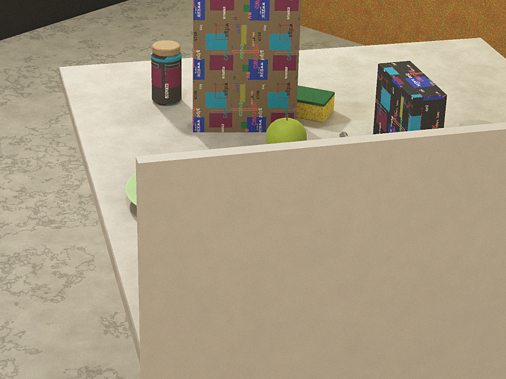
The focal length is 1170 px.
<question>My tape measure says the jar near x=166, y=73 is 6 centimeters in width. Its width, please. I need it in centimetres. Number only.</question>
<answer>6</answer>
